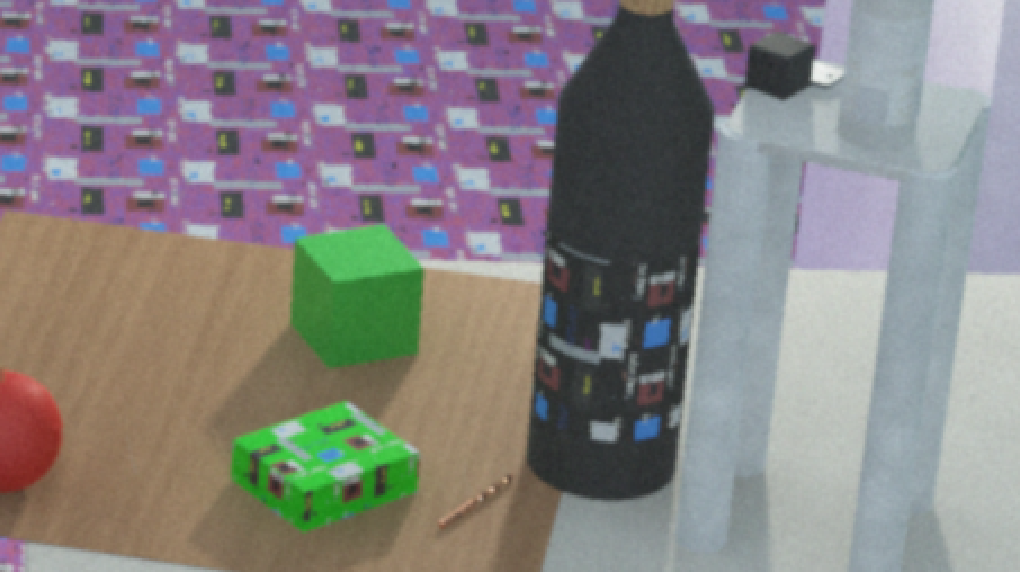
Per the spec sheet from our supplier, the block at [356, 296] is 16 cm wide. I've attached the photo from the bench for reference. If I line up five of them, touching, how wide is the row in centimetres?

80 cm

